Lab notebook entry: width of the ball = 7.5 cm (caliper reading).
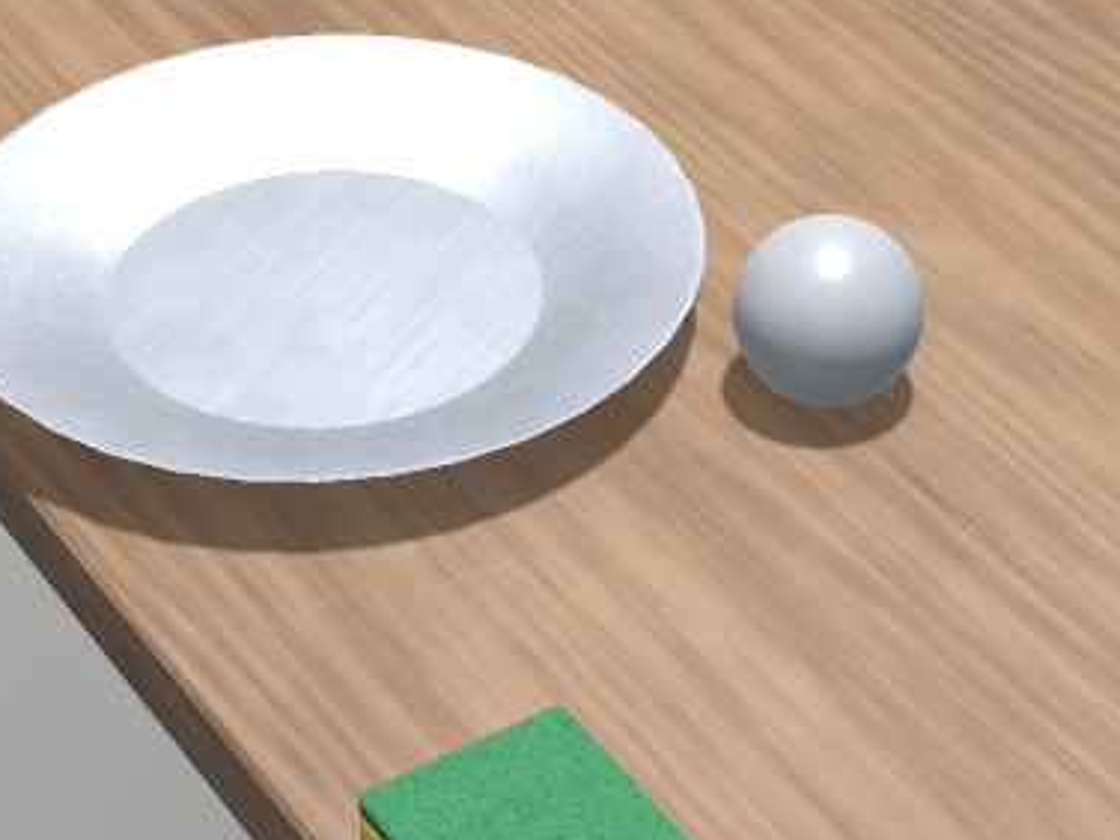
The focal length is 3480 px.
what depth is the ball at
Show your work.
Actual size = 7.5 cm, as given
Opposite edges: (734, 311), (921, 311)
Size in the image = 921 - 734 = 187 px
Distance from the camera = focal length * actual size / size in the image = 3480 * 7.5 / 187 = 139.6 cm
